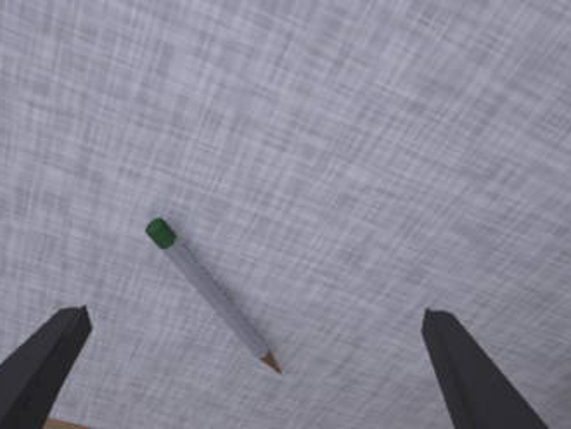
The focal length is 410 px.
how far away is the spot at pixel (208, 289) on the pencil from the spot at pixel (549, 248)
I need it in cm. 16.8
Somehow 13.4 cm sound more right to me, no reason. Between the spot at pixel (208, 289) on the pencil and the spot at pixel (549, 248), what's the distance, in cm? 16.8
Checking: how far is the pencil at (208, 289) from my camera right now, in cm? 21.1
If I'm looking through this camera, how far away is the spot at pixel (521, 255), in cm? 20.6
